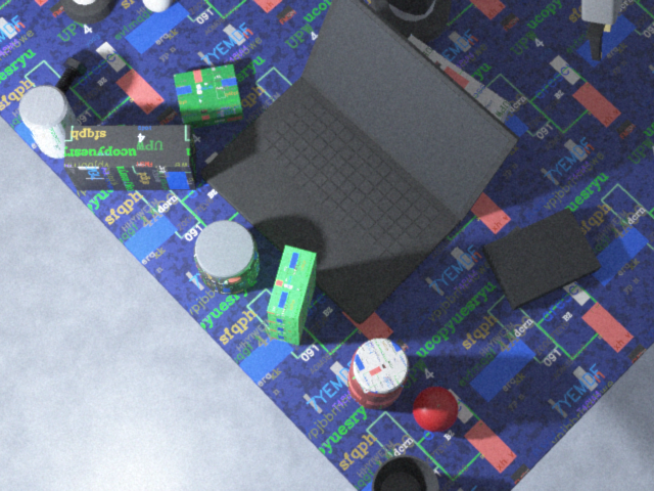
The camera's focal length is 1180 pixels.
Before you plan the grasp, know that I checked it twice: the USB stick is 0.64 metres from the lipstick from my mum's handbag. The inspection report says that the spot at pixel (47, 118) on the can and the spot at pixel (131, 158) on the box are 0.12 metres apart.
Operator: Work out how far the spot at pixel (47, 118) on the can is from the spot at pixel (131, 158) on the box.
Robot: 0.12 metres
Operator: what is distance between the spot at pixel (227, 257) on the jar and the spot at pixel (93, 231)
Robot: 1.11 metres
